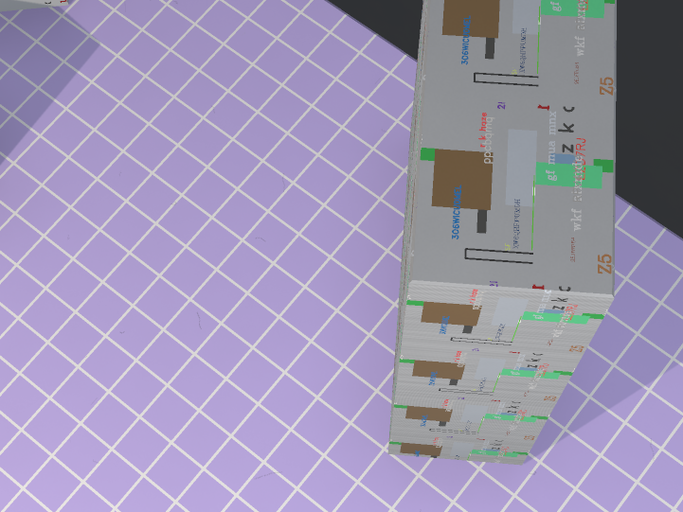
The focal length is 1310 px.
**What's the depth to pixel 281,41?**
~64.7 centimeters

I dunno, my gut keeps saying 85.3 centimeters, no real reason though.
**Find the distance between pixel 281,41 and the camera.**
~64.7 centimeters

